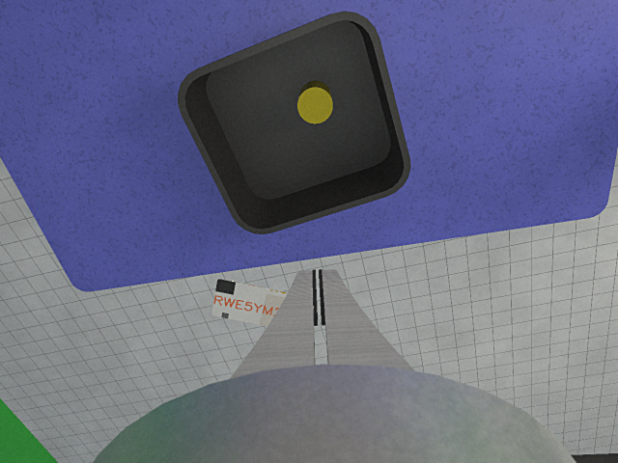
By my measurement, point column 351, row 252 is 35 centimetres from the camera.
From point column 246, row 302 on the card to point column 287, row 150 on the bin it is 15 centimetres.
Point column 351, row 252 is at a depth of 35 centimetres.
